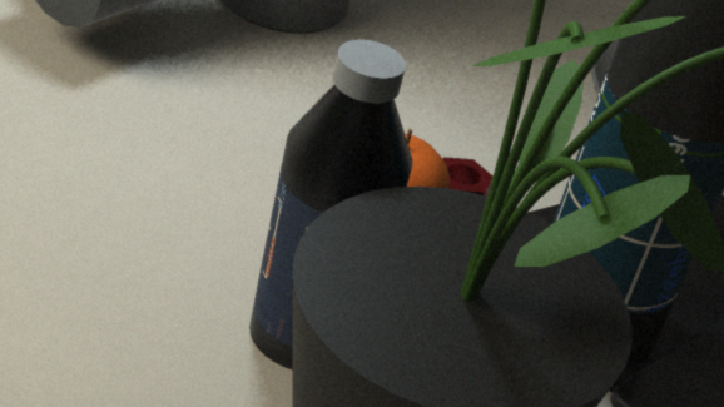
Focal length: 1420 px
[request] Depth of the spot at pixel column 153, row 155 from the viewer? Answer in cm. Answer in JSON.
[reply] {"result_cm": 81.6}
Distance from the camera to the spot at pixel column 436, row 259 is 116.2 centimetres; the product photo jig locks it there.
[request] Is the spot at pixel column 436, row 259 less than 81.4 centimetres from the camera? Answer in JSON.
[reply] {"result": false}
